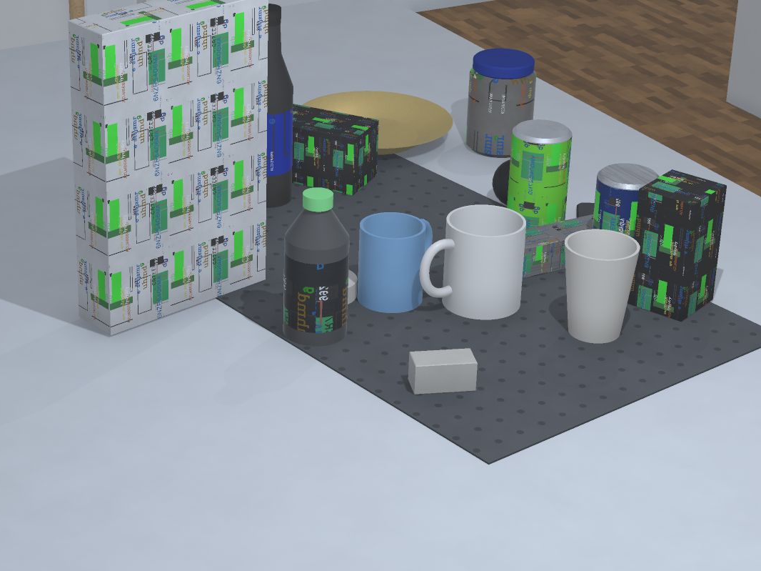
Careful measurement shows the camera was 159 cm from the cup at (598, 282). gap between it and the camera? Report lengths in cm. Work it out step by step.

Distance ≈ 159.0 cm (as stated)
No estimate is needed, so the answer is 159.0 cm.
